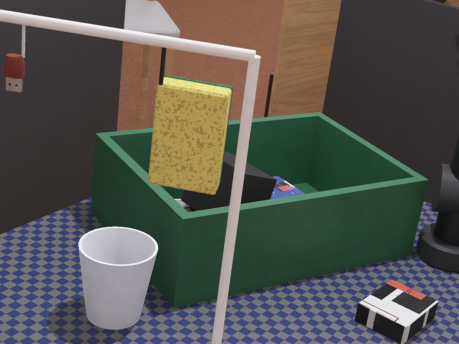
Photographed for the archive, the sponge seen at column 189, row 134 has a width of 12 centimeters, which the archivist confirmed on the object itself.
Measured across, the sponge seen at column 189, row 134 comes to 12 centimeters.
